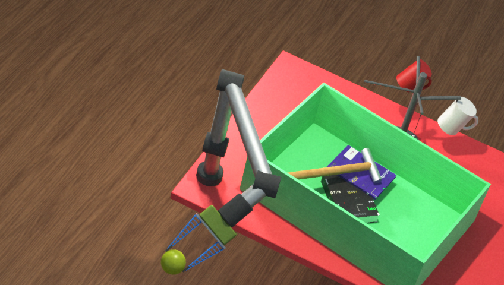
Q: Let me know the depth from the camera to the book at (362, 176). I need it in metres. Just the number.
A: 3.78
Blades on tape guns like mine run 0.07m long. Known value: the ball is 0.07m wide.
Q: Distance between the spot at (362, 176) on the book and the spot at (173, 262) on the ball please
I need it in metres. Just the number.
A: 0.83
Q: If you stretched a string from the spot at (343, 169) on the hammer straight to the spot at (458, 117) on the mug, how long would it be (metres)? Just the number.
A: 0.44
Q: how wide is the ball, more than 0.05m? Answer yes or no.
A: yes
